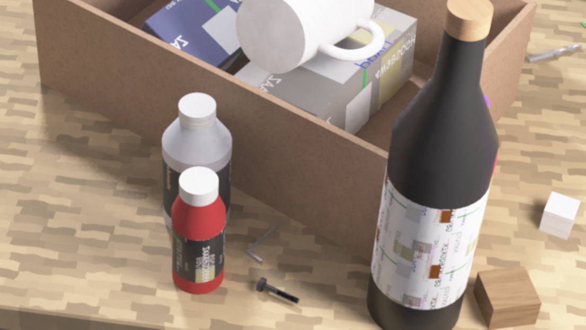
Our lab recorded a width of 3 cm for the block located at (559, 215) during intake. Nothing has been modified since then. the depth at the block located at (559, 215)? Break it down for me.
Physical span = 3.0 cm (from the question)
Opposite edges: (544, 210), (573, 220)
Apparent span = √((573 - 544)² + (220 - 210)²) = 31 px
Focal length ≈ 1210 px
Depth = focal length · physical span / apparent span = 1210 · 3.0 / 31 = 117.1 cm
